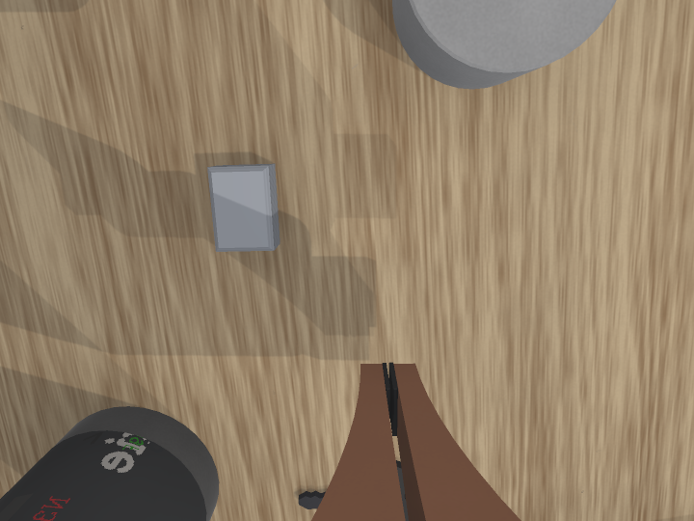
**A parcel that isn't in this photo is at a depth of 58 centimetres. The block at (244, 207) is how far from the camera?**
I'd say 14.1 centimetres.

